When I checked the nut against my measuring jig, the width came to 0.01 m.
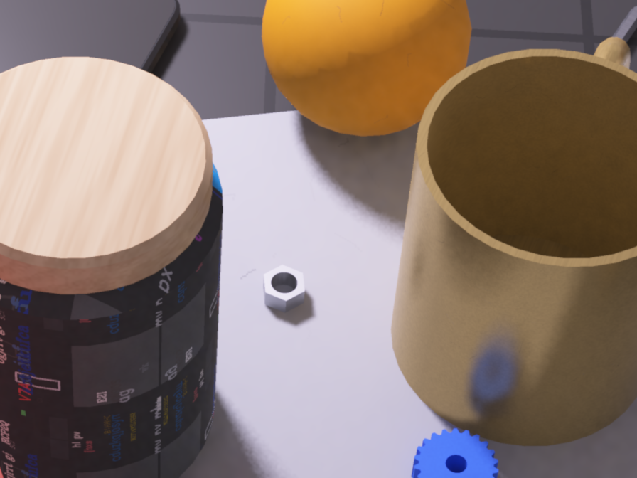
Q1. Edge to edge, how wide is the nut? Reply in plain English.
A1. In reality, the nut is 0.01 m wide.

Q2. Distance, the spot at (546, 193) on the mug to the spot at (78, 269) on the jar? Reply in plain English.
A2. The straight-line distance between the spot at (546, 193) on the mug and the spot at (78, 269) on the jar is 0.157 m.

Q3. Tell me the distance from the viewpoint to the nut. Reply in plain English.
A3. Measured from the camera, the nut is 0.581 m away.

